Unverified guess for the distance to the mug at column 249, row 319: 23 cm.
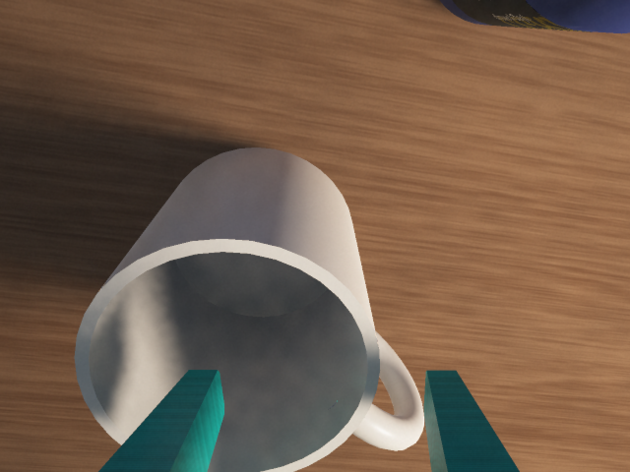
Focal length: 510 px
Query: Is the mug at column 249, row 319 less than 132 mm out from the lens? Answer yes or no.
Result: no
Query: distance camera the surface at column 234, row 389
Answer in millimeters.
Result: 163 mm.
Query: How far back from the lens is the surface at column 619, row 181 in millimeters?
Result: The depth is 186 mm.
